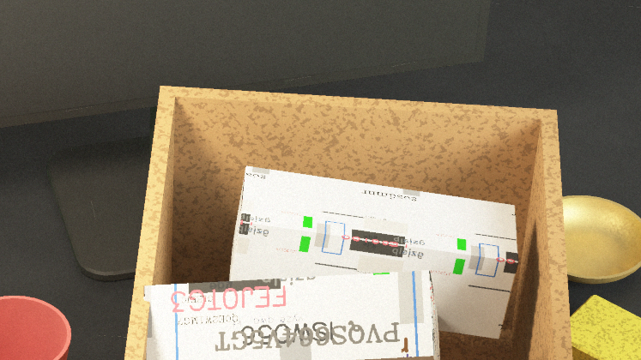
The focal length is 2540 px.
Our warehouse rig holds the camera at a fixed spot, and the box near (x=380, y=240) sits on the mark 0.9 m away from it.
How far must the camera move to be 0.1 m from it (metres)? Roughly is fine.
0.8
